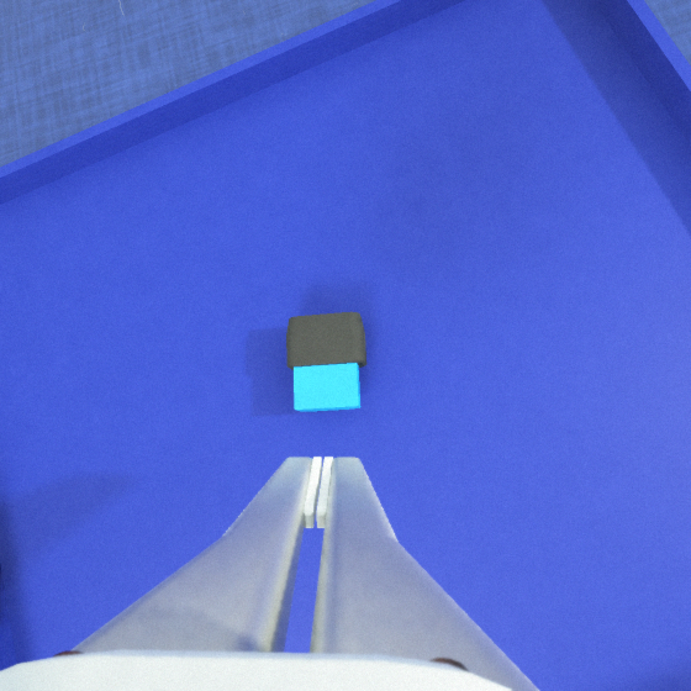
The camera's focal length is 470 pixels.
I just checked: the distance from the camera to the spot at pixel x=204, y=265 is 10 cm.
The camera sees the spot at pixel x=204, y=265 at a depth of 10 cm.
